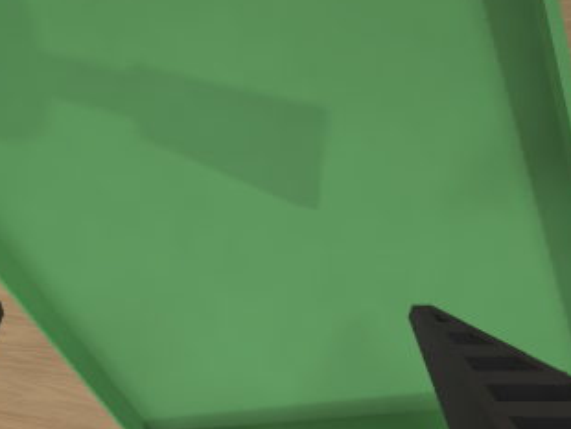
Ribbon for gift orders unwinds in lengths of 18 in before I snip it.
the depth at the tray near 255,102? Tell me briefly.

Approximately 5.4 in.

